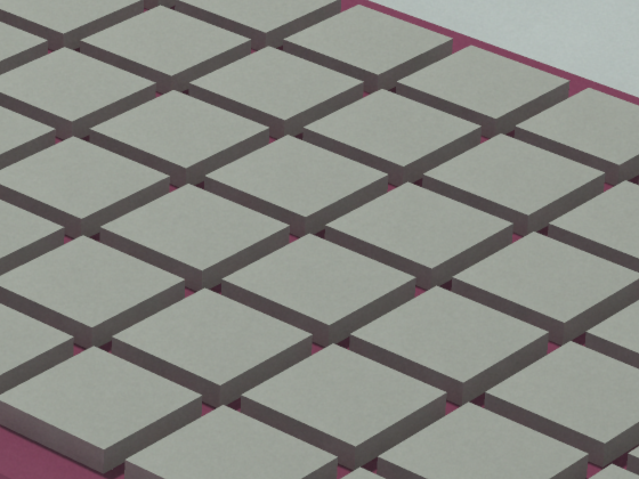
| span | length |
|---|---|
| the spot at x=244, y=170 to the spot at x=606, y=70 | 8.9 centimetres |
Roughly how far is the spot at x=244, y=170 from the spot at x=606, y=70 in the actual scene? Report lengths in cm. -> 8.9 centimetres.
